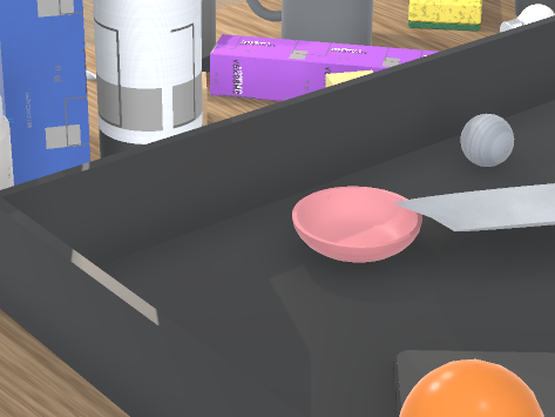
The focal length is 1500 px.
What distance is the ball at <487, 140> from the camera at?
About 43 inches.
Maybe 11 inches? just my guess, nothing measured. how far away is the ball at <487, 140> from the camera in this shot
About 43 inches.
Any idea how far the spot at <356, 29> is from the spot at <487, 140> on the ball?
About 10 inches.
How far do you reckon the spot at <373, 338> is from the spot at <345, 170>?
About 9 inches.
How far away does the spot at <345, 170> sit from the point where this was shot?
About 44 inches.
